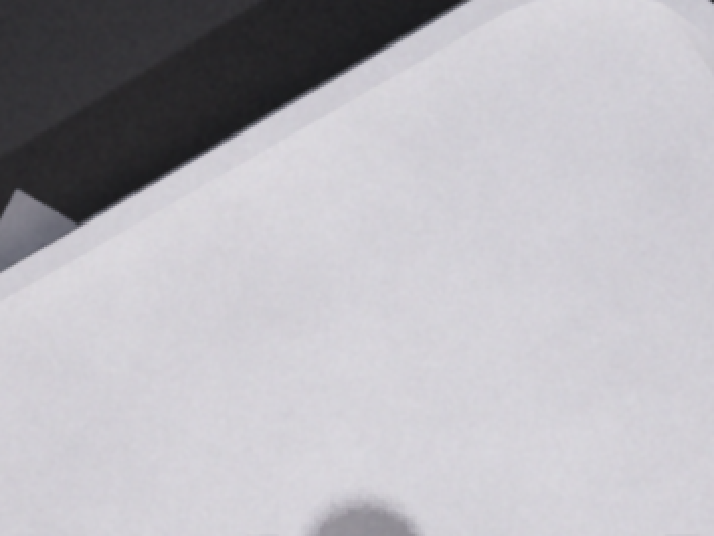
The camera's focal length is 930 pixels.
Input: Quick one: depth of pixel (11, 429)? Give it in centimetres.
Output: about 25.7 cm
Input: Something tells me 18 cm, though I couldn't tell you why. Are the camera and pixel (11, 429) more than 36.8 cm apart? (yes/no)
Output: no
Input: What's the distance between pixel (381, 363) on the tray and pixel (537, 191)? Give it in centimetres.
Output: about 6.1 cm
